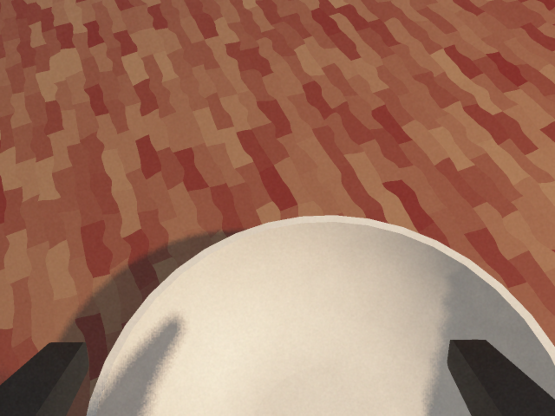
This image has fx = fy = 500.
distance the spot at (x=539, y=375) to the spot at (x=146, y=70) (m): 0.27
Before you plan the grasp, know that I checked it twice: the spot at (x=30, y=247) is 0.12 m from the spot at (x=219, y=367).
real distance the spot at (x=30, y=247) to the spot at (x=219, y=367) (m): 0.12
